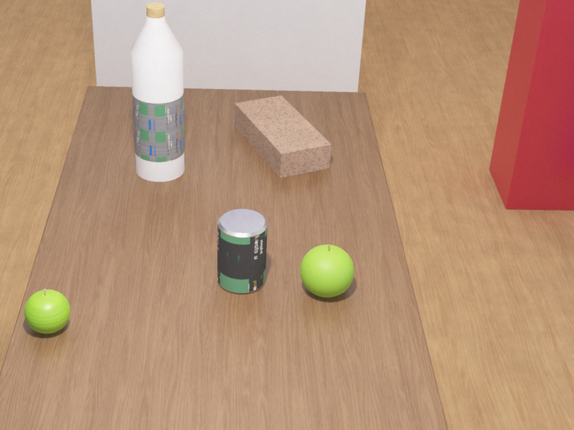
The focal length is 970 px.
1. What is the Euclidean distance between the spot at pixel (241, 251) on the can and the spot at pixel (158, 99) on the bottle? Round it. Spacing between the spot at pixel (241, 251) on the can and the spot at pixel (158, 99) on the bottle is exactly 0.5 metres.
0.5 metres.
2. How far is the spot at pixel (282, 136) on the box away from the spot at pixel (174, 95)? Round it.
0.3 metres.
